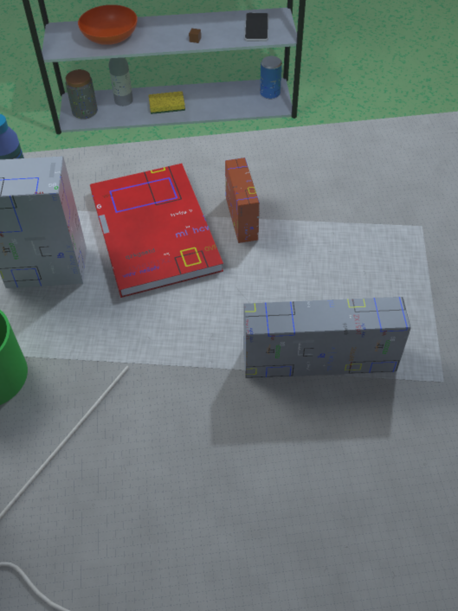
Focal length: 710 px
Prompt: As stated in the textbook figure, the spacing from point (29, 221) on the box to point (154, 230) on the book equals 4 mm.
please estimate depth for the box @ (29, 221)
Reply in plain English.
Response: About 797 mm from the camera.

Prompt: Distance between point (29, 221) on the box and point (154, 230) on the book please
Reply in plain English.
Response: That 4 mm doesn't fit this picture. I'd estimate 183 mm.

